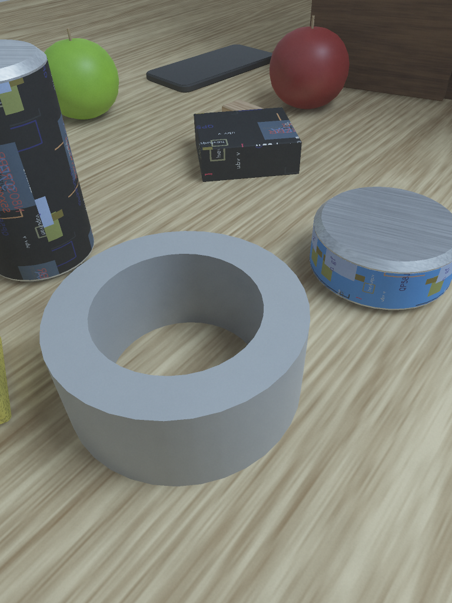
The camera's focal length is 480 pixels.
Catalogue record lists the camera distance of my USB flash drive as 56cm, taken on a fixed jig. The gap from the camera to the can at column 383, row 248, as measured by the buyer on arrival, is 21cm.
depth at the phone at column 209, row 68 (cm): 47
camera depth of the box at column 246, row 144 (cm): 30
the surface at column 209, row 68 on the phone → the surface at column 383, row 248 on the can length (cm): 34
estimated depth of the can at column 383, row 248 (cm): 21
